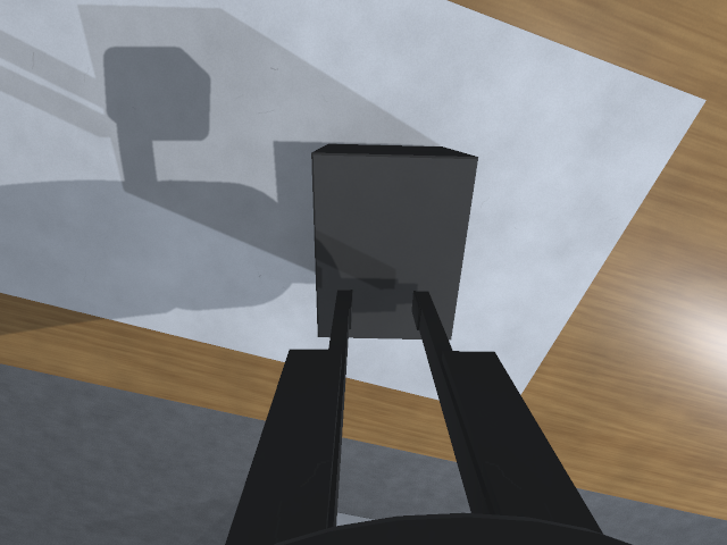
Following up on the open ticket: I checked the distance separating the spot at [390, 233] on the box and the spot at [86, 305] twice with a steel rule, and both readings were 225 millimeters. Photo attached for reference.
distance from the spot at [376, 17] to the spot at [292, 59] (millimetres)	47
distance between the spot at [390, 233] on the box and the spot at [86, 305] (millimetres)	225
